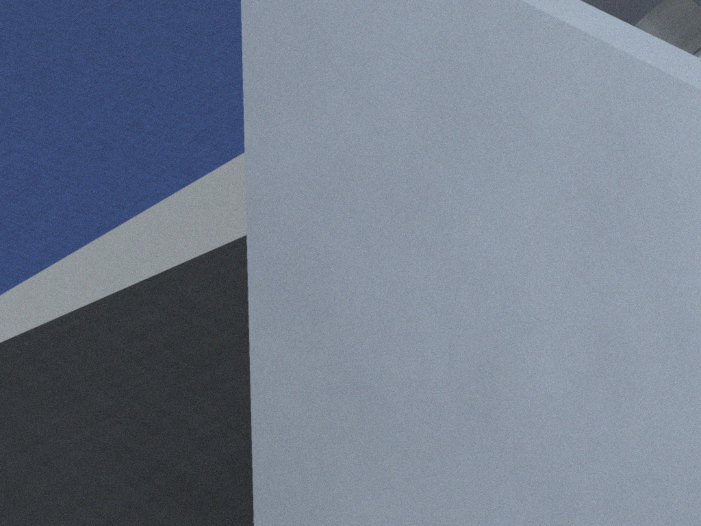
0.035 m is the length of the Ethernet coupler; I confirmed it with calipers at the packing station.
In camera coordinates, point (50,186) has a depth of 2.686 m.
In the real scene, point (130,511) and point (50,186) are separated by 2.1 m, point to point.
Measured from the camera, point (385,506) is 0.488 m away.
